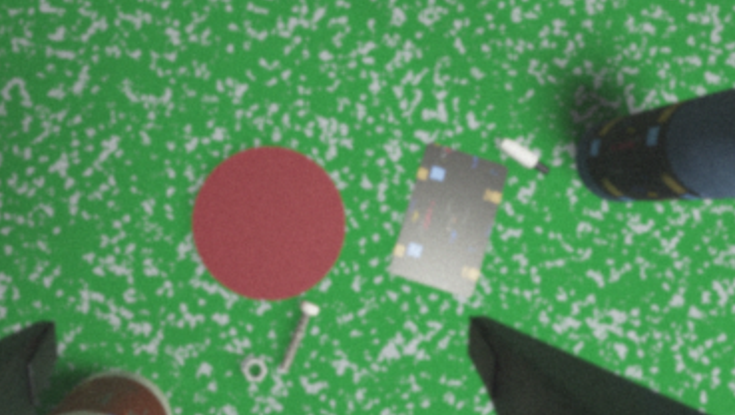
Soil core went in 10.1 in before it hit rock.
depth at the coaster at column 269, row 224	17 in
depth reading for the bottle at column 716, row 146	13.6 in
